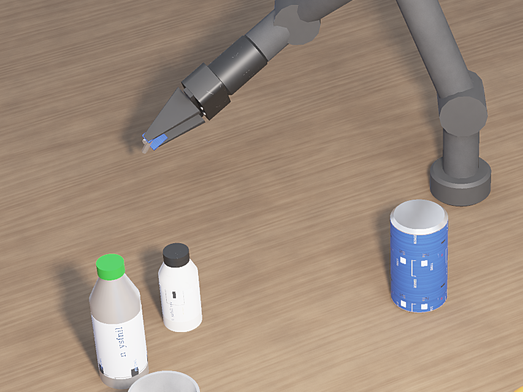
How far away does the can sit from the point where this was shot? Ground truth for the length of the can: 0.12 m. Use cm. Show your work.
True size = 12.0 cm (your figure)
Edges: (419, 199), (419, 313)
Apparent size = 313 - 199 = 114 px
Focal length: about 1680 px
Distance from the camera = focal length * true size / apparent size = 1680 * 12.0 / 114 = 176.8 cm
